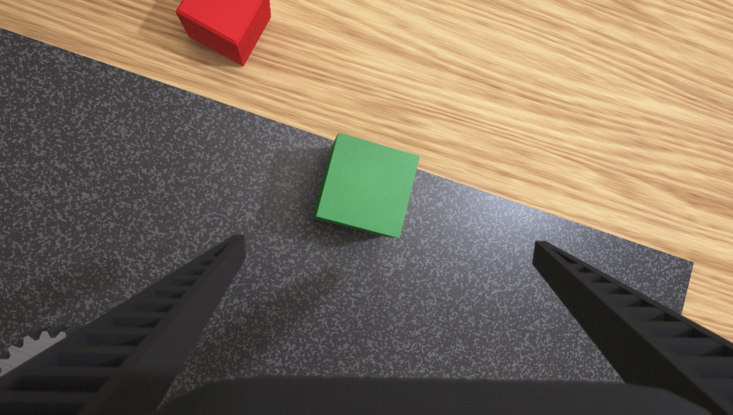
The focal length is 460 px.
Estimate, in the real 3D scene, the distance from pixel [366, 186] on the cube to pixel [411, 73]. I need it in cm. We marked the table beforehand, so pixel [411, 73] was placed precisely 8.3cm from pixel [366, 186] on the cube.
8.3cm.
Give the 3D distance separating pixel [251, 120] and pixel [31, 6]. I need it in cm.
11.7cm.
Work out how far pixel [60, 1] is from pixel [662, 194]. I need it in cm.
34.5cm.
